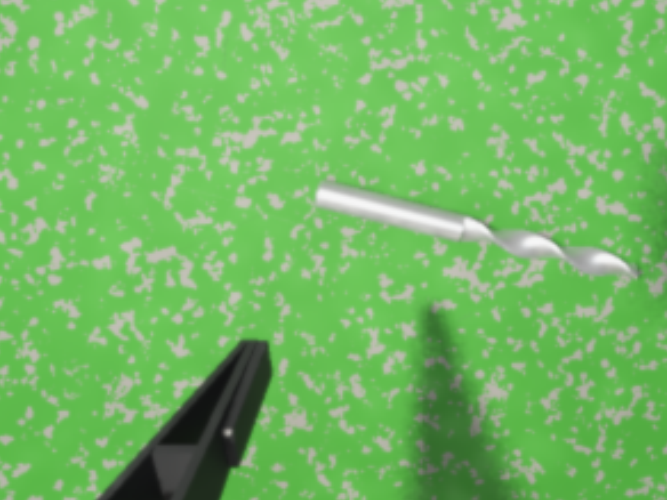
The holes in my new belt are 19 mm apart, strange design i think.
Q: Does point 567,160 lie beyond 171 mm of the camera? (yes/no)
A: yes
